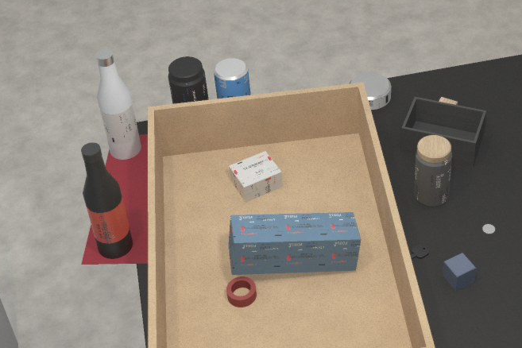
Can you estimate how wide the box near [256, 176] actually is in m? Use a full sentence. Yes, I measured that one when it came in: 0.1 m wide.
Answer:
For the box near [256, 176], the width is 0.1 m.
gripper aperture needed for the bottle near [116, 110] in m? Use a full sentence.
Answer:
The true width of the bottle near [116, 110] is 0.07 m.
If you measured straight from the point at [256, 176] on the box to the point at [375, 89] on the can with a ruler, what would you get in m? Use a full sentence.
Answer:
In the real scene, the point at [256, 176] on the box and the point at [375, 89] on the can are separated by 0.39 m, point to point.
